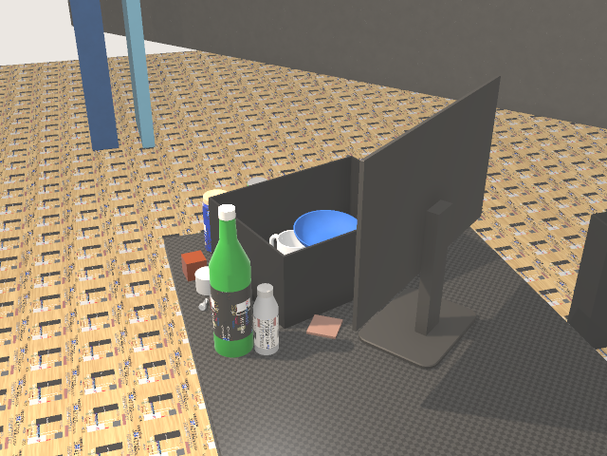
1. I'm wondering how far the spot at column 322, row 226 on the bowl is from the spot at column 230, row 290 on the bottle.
0.4 m.
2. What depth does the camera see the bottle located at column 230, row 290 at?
1.3 m.
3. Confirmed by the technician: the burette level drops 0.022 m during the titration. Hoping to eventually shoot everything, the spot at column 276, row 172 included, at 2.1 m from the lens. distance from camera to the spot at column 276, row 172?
3.9 m.
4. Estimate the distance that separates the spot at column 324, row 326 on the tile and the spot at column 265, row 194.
0.4 m.
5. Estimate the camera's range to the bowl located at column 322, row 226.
1.6 m.
